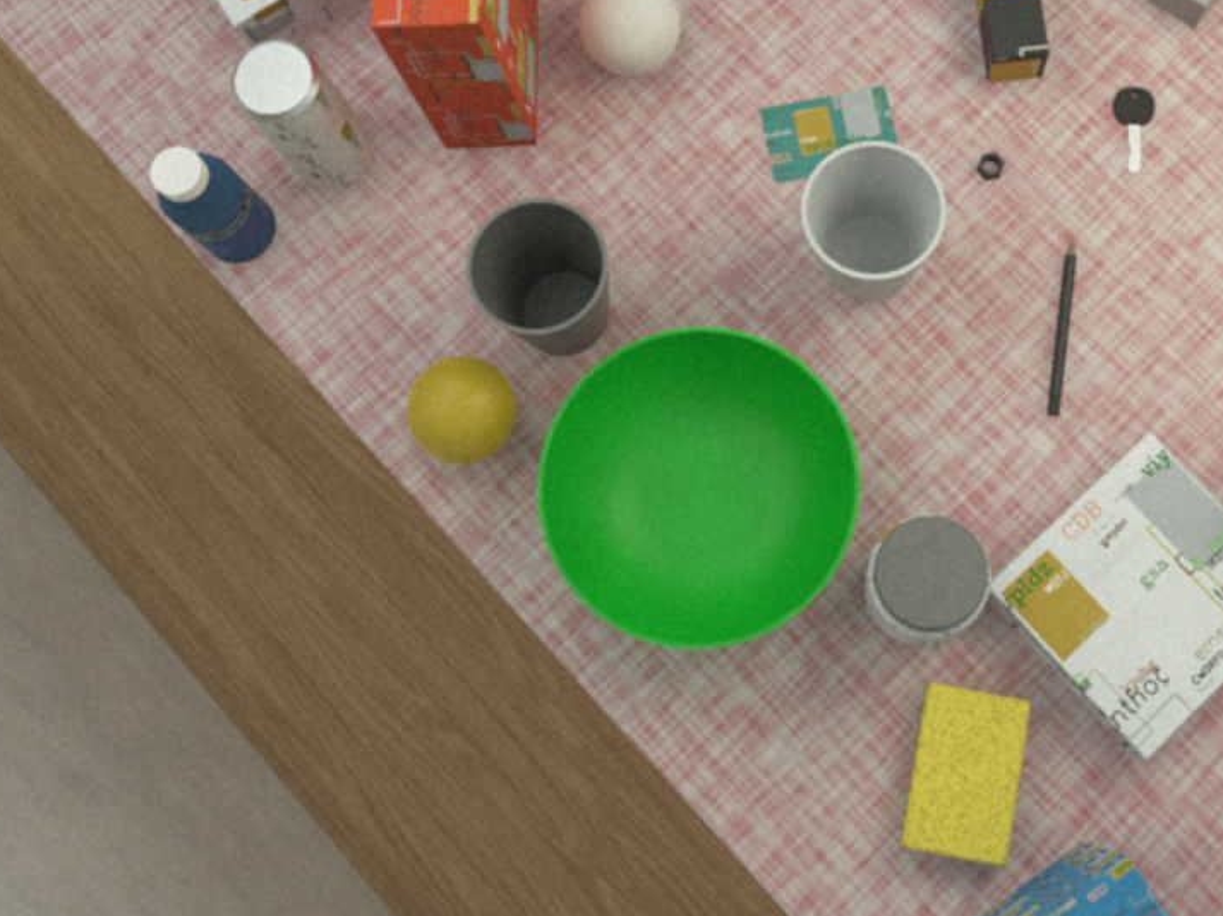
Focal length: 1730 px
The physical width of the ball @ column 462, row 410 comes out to 6 centimetres.
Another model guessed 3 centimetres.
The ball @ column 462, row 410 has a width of 6 centimetres.
